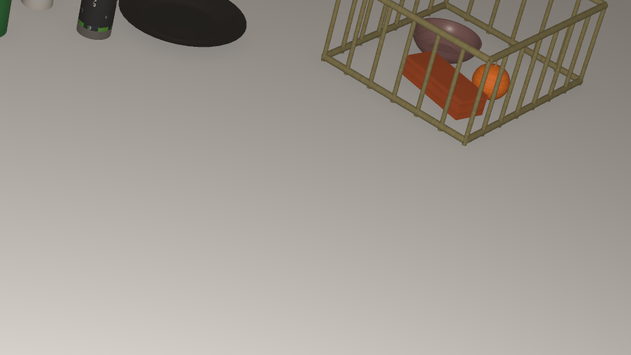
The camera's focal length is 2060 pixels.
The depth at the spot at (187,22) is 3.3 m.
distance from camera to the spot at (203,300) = 2.69 m
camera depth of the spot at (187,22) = 3.3 m
